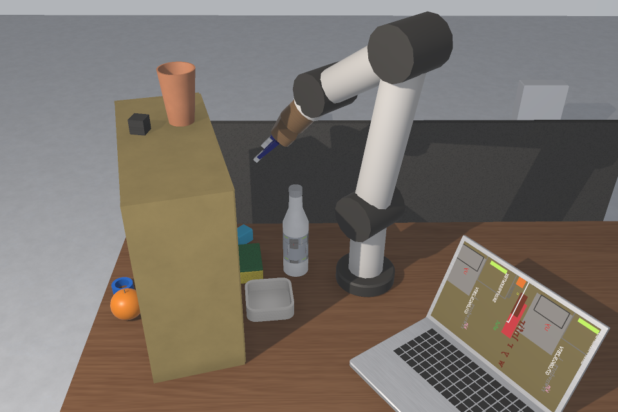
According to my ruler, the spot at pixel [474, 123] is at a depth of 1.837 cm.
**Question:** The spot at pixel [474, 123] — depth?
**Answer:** About 1.837 metres, going by the photo. Is 1.837 cm a typo?

